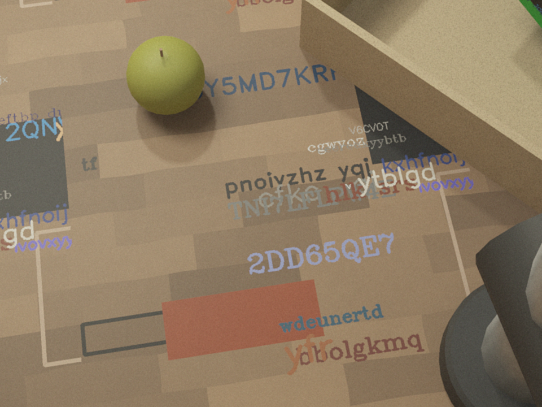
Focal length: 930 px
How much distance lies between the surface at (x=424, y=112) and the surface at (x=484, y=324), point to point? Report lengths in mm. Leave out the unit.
192

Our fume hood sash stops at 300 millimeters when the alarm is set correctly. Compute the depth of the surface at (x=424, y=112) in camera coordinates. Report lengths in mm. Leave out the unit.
801

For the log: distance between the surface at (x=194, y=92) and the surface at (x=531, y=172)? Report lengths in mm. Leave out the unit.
290

